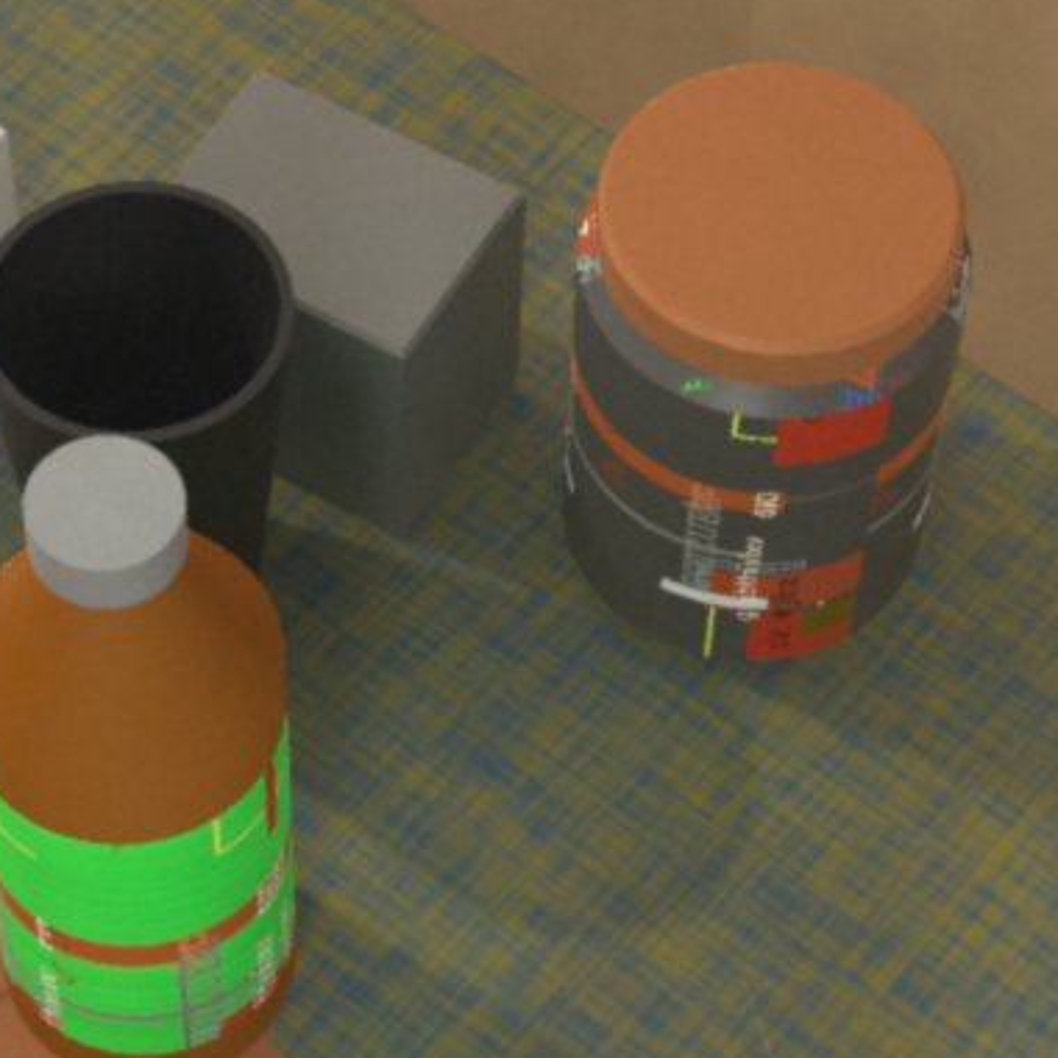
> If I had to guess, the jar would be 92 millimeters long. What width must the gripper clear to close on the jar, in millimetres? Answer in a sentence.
Measured across, the jar comes to 81 millimeters.
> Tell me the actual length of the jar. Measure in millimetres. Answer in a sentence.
Along its longest axis, the jar measures 137 millimeters.
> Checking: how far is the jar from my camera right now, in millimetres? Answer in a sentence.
The range from the camera to the jar is 858 millimeters.
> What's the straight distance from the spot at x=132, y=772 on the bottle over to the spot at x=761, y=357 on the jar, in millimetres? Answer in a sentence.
The spot at x=132, y=772 on the bottle and the spot at x=761, y=357 on the jar are 164 millimeters apart.
